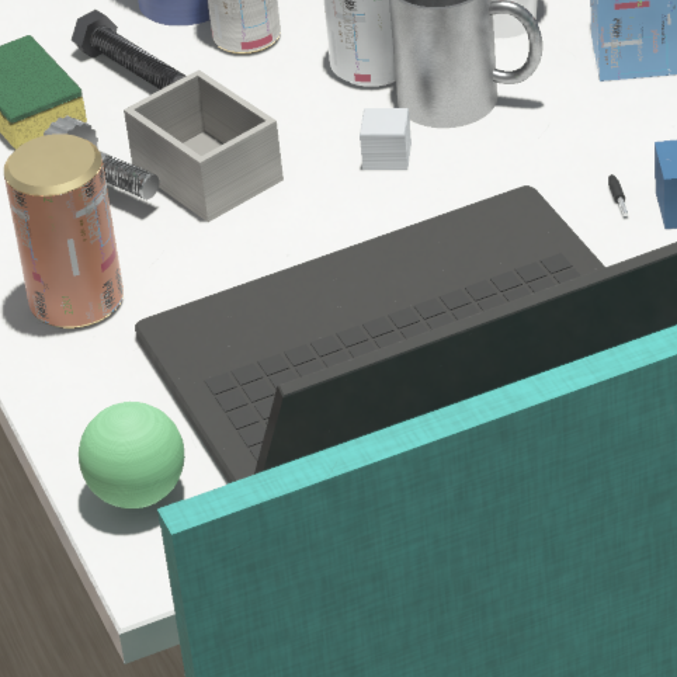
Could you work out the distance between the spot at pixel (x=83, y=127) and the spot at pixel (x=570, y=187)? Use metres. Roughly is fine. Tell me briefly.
Straight line: 0.4 m.
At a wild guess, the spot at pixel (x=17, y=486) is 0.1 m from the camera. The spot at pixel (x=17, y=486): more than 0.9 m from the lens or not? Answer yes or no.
yes
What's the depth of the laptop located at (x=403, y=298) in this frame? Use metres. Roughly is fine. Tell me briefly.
Around 1.9 m.
